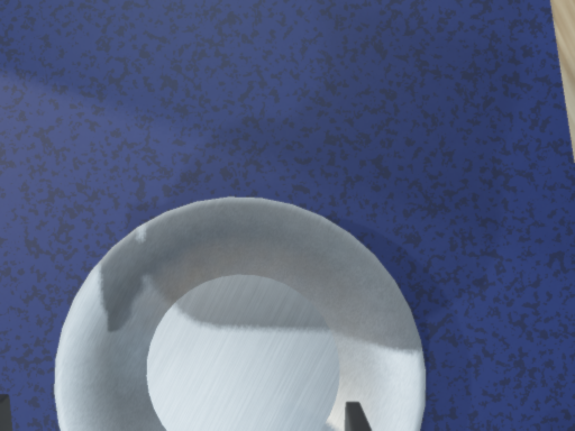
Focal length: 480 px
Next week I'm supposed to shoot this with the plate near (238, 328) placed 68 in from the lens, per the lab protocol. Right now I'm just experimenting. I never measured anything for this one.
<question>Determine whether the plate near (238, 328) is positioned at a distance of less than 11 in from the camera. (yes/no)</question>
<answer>yes</answer>
